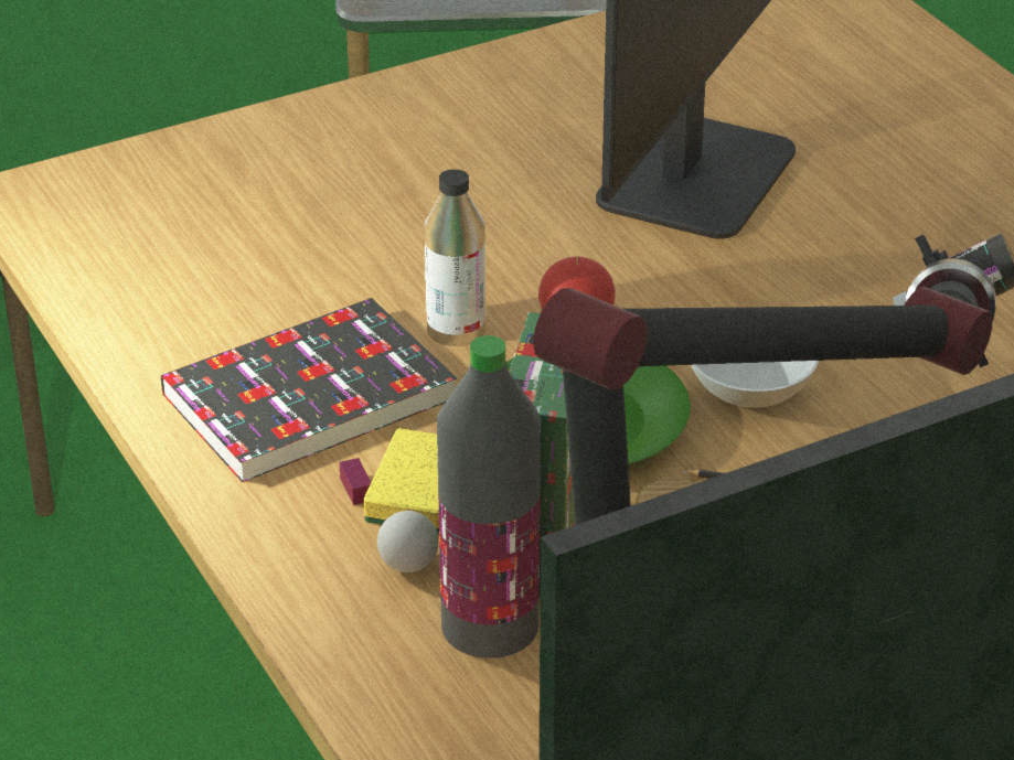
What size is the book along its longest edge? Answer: 0.25 m
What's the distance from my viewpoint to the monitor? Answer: 2.75 m
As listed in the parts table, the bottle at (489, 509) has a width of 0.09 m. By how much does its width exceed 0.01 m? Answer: 0.08 m
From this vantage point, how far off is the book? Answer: 2.72 m
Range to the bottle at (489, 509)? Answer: 2.31 m
